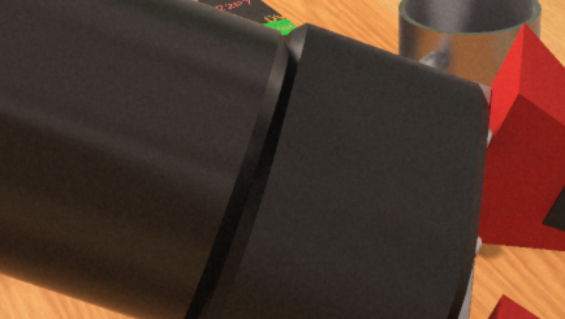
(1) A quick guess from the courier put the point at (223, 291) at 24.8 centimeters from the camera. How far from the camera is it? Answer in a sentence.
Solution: Relative to the camera, the point at (223, 291) sits at a depth of 29.1 centimeters.
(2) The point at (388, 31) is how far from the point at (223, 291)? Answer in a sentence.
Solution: The Euclidean distance from the point at (223, 291) to the point at (388, 31) measures 63 centimeters.
